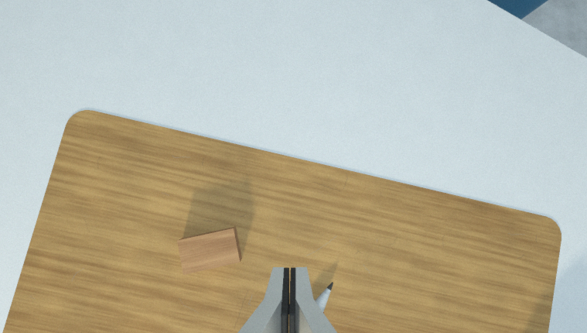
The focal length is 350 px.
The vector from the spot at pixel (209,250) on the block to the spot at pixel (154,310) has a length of 0.069m.
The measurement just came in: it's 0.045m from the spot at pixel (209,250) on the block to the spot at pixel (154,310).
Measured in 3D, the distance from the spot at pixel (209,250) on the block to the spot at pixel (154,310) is 0.045m.
